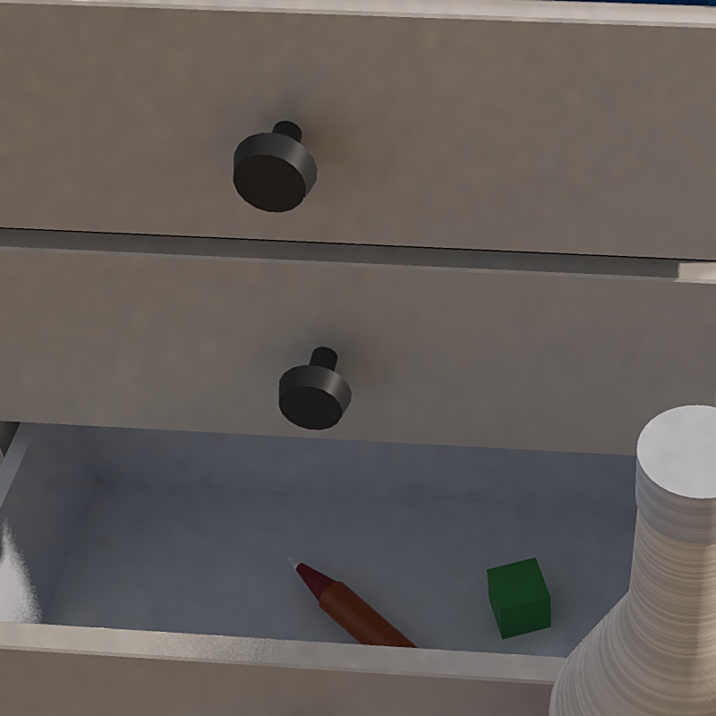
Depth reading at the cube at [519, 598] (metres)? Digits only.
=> 0.664
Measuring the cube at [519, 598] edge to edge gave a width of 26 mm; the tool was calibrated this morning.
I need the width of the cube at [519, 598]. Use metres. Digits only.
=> 0.026
